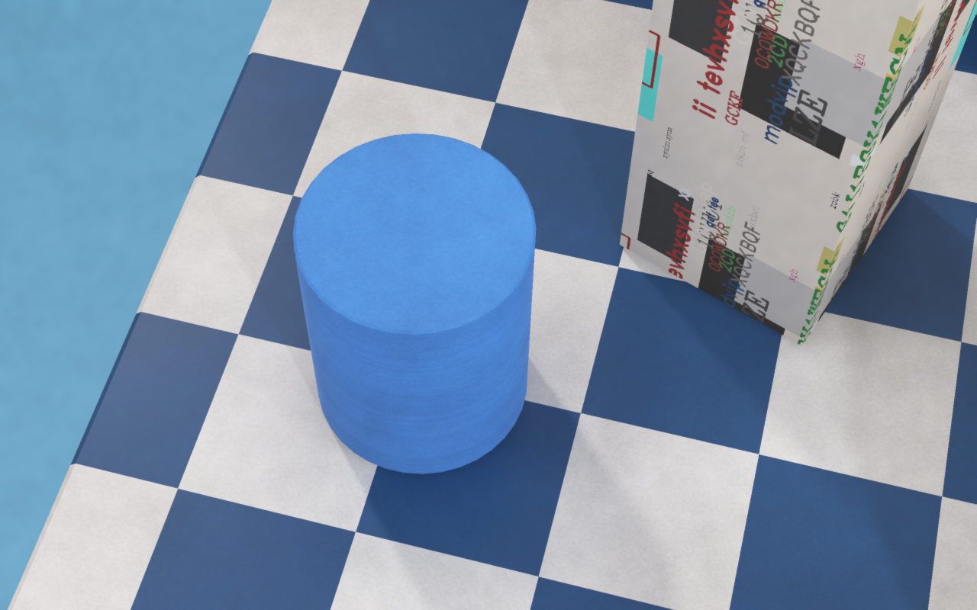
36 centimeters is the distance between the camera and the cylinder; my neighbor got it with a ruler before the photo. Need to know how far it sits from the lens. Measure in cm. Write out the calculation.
Depth ≈ 36.0 cm, as given
Answer: 36.0 cm
